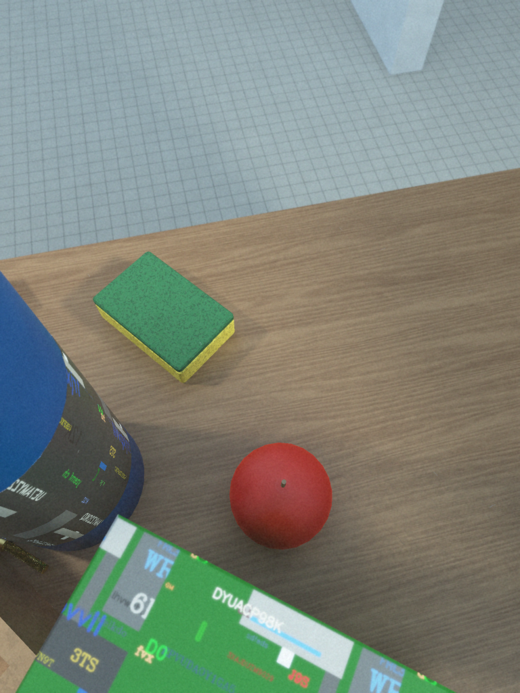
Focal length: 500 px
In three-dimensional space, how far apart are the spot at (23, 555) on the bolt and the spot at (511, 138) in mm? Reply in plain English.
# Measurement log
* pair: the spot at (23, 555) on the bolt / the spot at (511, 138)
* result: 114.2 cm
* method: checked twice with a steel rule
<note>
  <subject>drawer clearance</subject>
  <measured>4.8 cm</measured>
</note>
Straight line: 1142mm.
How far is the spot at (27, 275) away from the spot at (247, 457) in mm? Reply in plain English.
I get 180mm.
